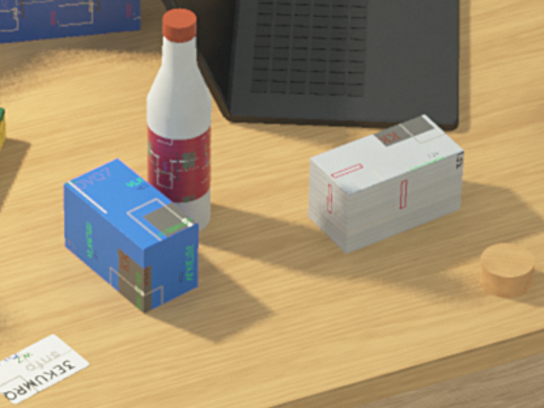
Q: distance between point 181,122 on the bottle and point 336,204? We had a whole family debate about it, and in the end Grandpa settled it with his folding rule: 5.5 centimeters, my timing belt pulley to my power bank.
About 17 centimeters, straight-line.
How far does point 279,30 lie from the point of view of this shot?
It's about 350 centimeters away.
